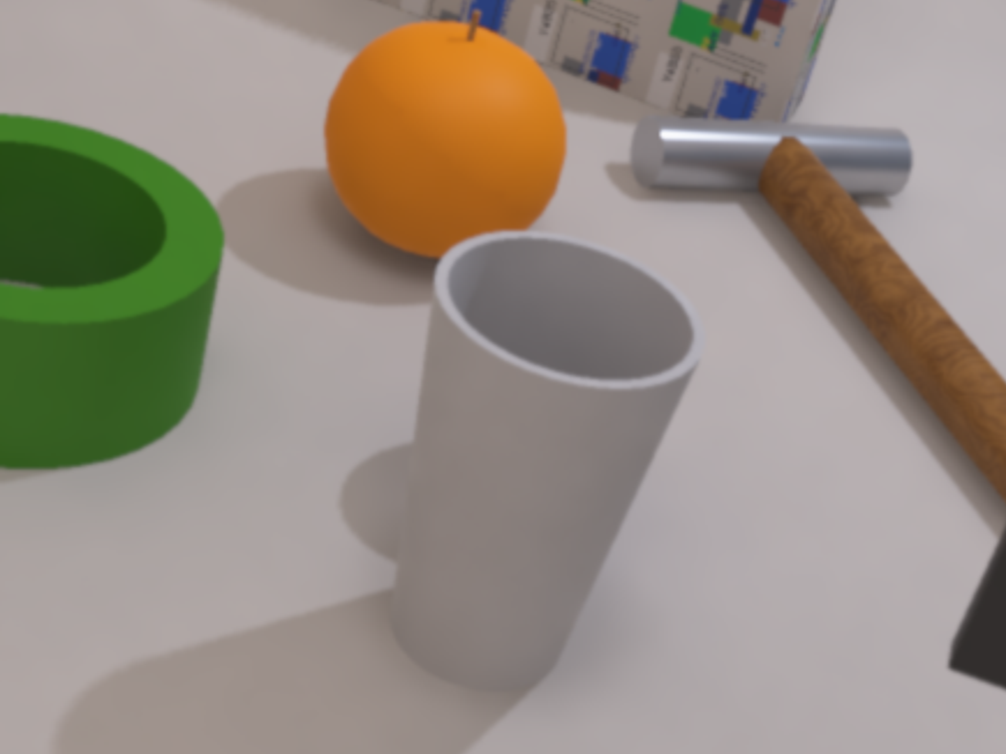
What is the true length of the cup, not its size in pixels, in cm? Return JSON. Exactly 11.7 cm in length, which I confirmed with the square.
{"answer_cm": 11.7}

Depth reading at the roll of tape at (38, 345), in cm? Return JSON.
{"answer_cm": 55.1}

